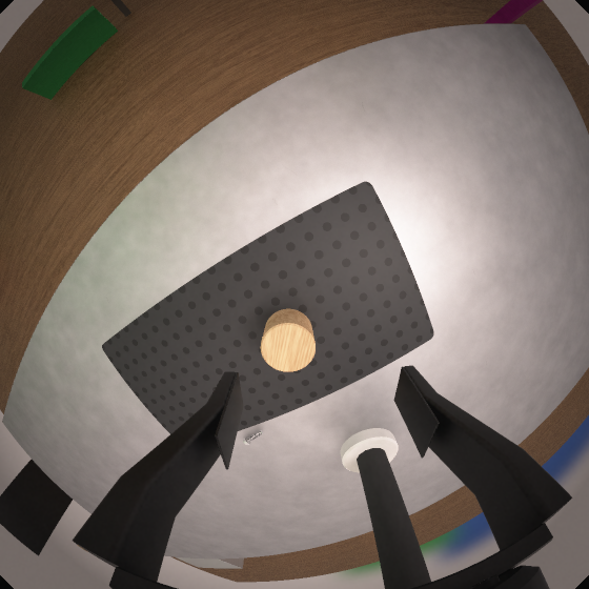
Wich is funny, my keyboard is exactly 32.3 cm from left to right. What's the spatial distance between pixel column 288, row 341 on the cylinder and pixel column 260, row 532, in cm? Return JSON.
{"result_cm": 58.7}
